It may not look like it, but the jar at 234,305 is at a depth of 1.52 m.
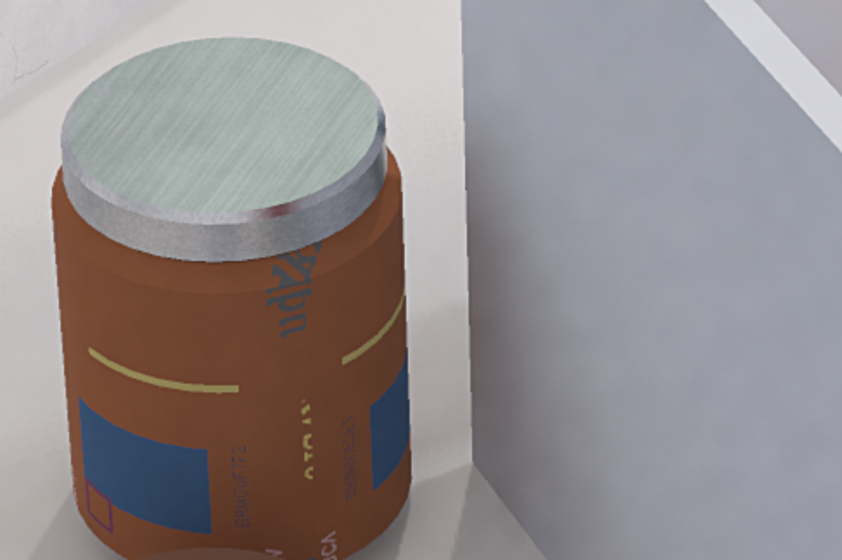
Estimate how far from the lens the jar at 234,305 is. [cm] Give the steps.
Depth: about 152.0 cm (your figure)
There's nothing to calculate: the depth is 152.0 cm.
